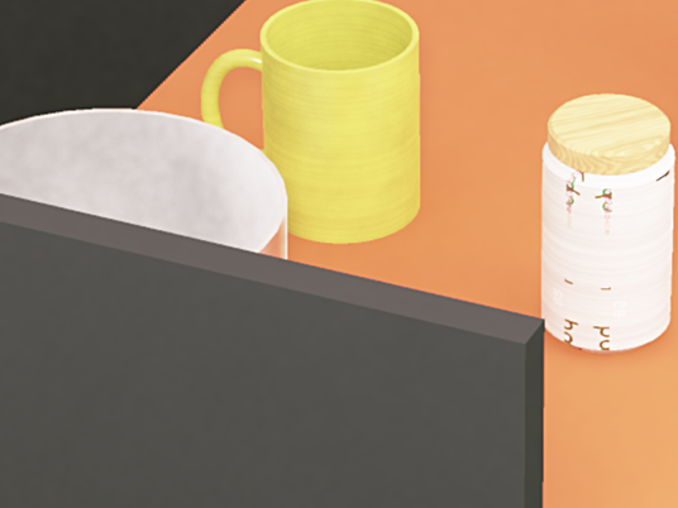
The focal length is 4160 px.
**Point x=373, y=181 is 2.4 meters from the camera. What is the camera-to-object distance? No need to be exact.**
2.4 meters

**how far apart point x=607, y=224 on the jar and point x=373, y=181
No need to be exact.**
0.2 meters

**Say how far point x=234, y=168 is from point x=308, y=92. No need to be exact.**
0.1 meters

